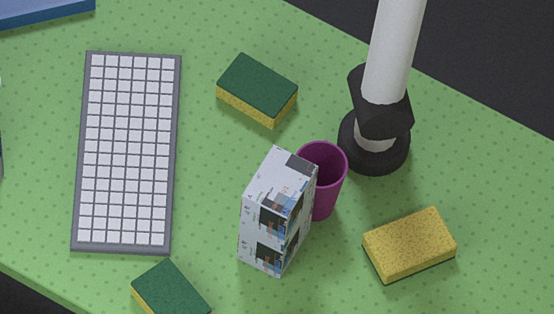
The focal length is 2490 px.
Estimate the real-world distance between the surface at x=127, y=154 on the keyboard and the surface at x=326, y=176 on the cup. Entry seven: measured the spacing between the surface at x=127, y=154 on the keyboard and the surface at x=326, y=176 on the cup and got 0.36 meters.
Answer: 0.36 meters
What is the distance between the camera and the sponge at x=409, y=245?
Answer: around 4.36 meters
